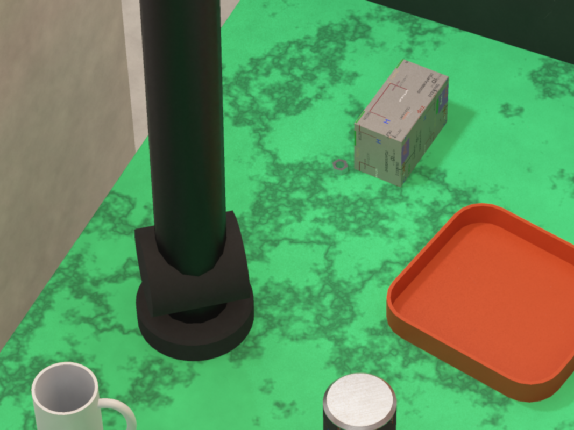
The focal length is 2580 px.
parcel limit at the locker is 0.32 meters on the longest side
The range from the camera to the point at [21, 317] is 3.36 meters.
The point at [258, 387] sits 2.72 meters from the camera.
